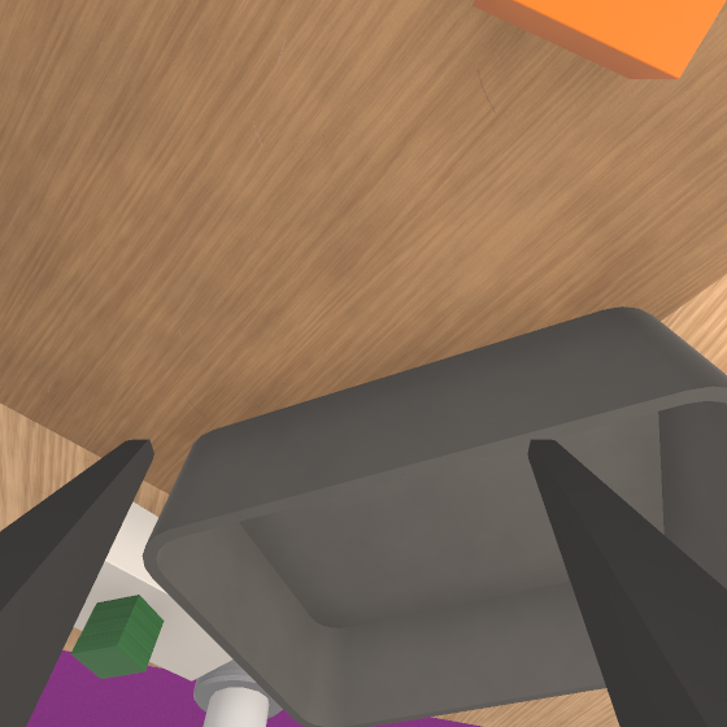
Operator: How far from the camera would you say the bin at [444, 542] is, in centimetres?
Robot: Approx. 34.7 cm.
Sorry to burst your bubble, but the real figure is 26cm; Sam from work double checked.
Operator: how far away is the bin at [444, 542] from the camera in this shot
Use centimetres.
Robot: 26 cm.
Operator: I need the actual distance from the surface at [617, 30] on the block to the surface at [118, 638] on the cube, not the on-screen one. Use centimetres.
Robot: Approx. 29.4 cm.
